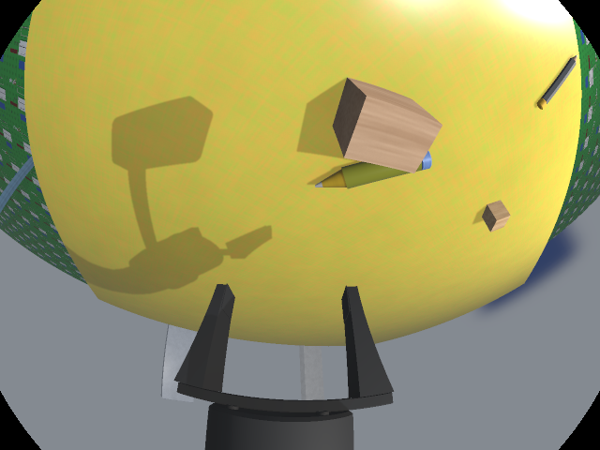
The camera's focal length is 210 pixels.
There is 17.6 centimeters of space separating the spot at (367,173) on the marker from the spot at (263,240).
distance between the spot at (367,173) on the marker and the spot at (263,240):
17.6 centimeters
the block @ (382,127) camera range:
11.9 centimeters
